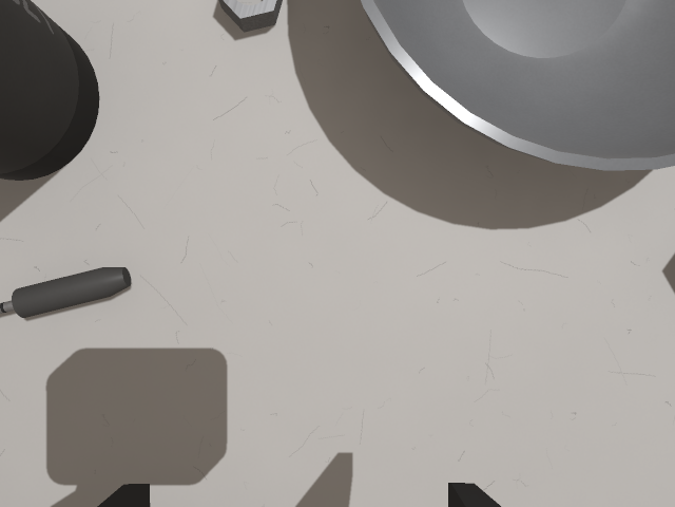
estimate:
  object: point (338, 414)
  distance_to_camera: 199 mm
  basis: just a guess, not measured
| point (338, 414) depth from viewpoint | 166 mm. |
